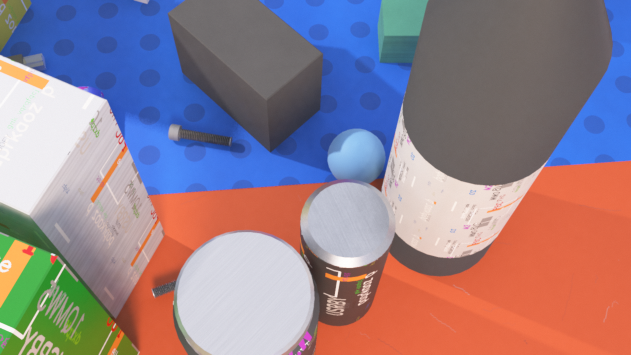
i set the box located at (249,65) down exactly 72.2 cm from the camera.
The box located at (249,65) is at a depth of 72.2 cm.
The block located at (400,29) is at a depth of 81.4 cm.
